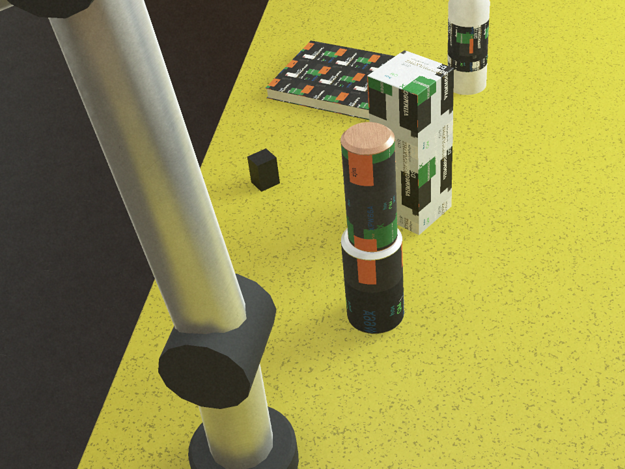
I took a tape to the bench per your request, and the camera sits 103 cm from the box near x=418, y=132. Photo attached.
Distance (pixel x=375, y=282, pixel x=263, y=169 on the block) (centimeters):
31
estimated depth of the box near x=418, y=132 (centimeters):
103
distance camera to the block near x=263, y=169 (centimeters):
120
